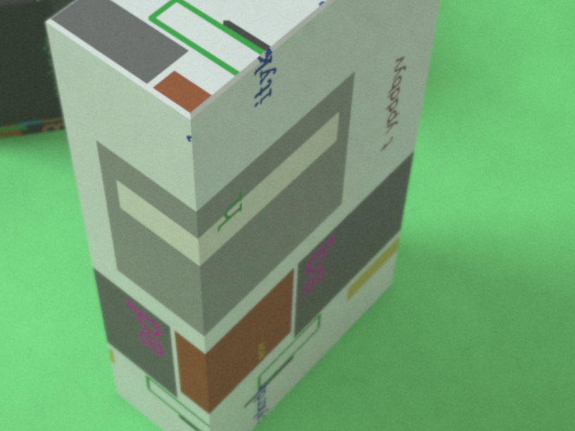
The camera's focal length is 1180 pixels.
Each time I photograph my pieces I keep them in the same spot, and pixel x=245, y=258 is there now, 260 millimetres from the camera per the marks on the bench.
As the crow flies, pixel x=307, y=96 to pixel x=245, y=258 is 42 millimetres.
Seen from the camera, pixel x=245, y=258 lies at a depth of 260 millimetres.
